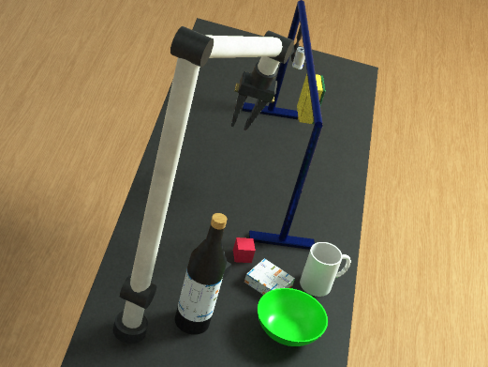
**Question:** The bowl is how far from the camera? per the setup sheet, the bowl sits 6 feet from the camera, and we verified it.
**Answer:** 6 feet

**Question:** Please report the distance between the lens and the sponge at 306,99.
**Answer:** 6 feet

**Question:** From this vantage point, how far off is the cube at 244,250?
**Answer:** 6 feet

